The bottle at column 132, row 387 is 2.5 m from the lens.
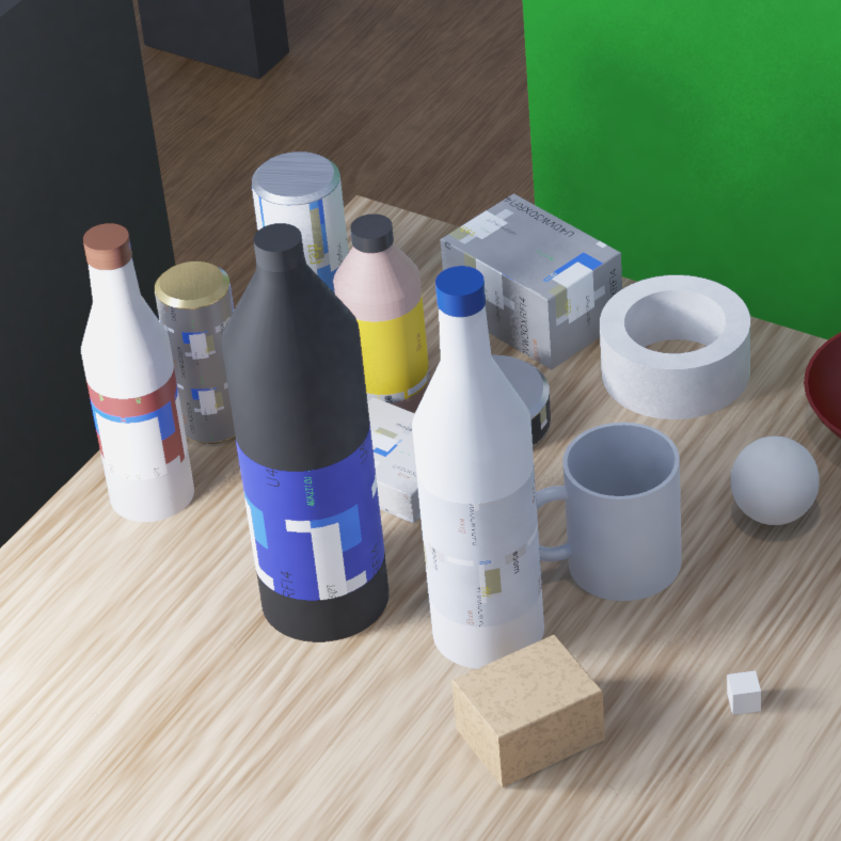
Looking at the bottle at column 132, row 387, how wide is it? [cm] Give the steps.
Depth: about 250.0 cm (your figure)
Edges: (86, 380), (173, 364)
Apparent size = sqrt((173 - 86)^2 + (380 - 364)^2) = 88 px
Focal length: about 2900 px
Actual size = depth * apparent size / focal length = 250.0 * 88 / 2900 = 7.6 cm
